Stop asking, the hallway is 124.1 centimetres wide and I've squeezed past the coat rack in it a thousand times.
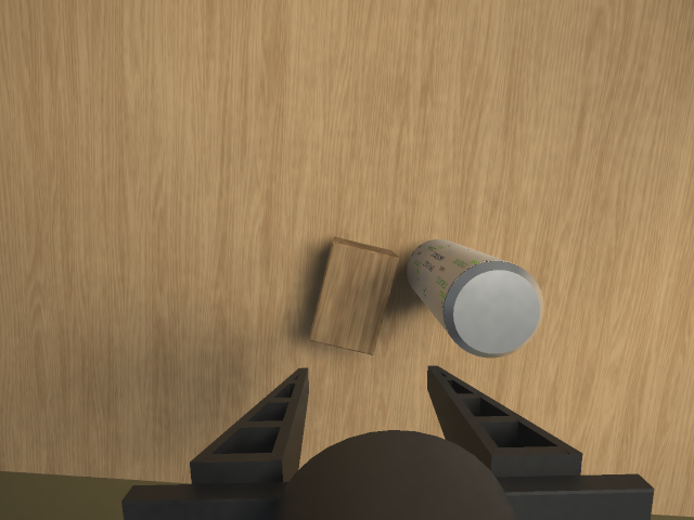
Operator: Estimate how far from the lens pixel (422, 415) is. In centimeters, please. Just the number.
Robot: 34.9
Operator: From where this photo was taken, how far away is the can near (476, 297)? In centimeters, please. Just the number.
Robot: 19.6
